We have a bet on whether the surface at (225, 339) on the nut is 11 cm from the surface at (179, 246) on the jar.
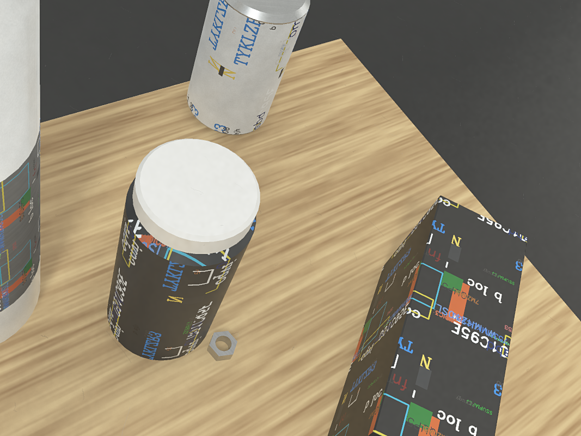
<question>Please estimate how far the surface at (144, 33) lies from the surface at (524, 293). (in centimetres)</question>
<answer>156.4 cm</answer>
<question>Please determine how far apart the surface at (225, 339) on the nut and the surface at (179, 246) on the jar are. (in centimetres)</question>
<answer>14 cm</answer>
